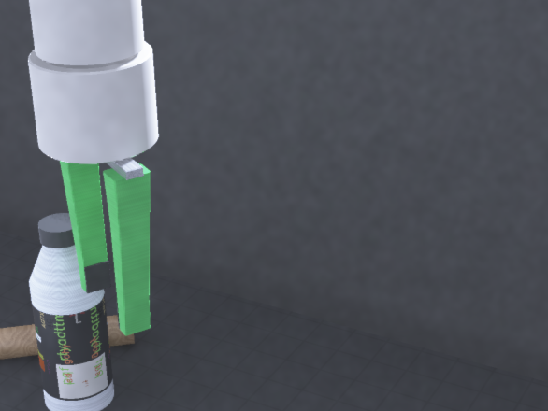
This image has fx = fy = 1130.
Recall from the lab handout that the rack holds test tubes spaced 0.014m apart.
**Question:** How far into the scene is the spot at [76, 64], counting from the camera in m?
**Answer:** 0.637m

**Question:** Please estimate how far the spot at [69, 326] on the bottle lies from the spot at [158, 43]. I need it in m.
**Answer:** 0.301m

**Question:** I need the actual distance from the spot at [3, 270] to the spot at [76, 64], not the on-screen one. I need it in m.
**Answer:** 0.458m

